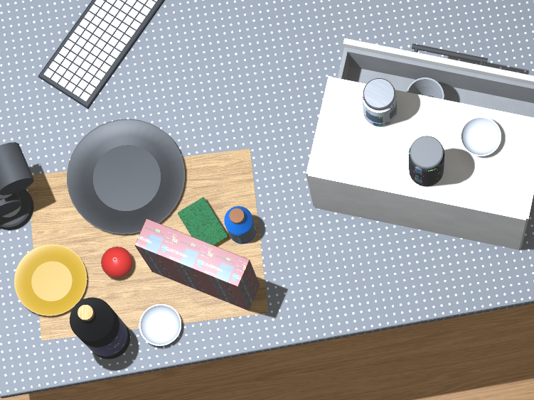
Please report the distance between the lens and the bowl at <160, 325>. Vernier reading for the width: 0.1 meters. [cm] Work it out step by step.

Actual size = 10.0 cm (as stated)
Edge pixels: (139, 325), (180, 325)
Size in pixels = 180 - 139 = 41 px
Focal length ~ 2020 px
Distance = focal length * actual size / size in pixels = 2020 * 10.0 / 41 = 492.7 cm
